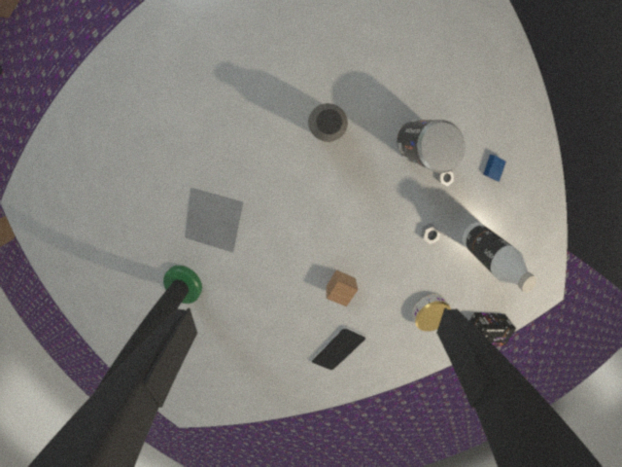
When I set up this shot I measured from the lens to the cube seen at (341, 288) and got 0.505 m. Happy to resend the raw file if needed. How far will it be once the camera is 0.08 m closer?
0.425 m.
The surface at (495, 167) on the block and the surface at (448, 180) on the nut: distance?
Approx. 0.106 m.
